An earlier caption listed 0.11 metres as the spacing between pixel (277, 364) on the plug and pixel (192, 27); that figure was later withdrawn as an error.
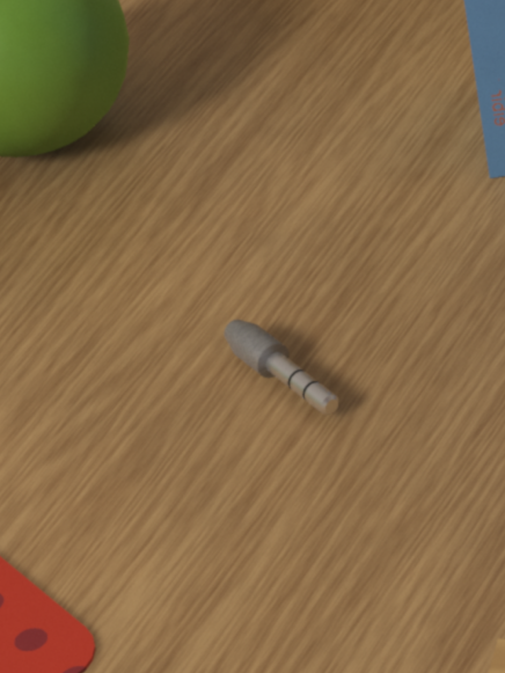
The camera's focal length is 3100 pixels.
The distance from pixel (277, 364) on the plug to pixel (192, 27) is 0.212 metres.
